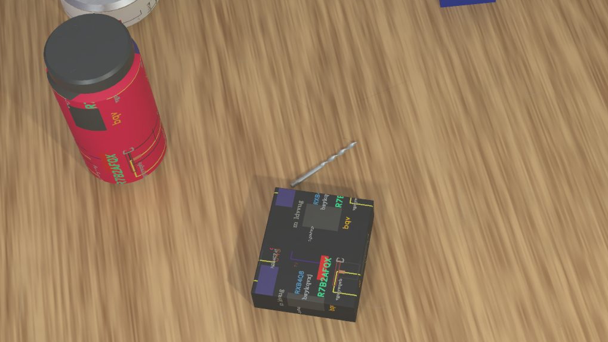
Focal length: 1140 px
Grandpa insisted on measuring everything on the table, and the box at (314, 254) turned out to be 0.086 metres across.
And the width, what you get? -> 0.086 metres
